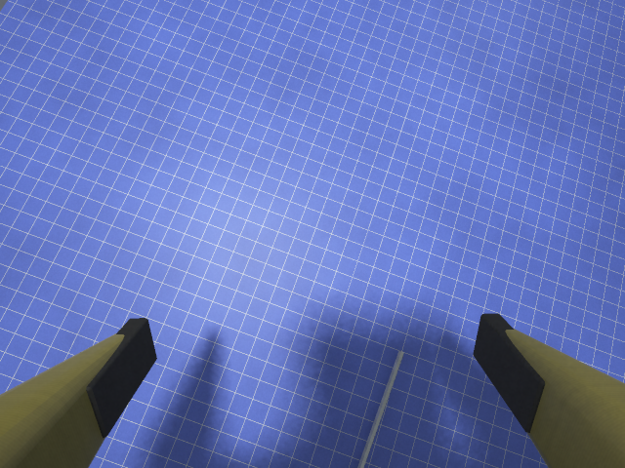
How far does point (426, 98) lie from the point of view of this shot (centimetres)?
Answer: 19.4cm
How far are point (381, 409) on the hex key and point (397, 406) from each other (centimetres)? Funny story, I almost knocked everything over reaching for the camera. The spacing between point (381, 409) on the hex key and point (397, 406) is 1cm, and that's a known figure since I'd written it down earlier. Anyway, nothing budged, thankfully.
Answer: 1cm
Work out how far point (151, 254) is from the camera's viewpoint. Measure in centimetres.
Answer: 16.8cm
